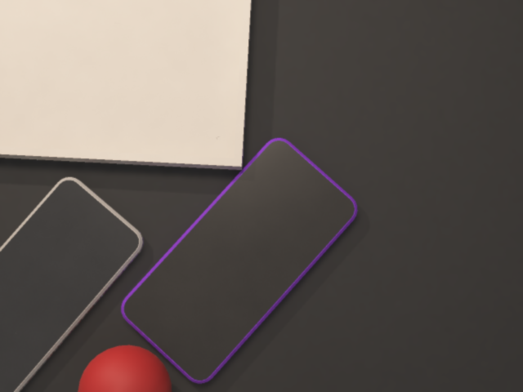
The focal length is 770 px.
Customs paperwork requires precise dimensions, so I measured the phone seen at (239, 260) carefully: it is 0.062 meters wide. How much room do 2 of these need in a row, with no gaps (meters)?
That comes to 0.124 meters.
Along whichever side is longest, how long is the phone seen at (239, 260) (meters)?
0.129 meters.
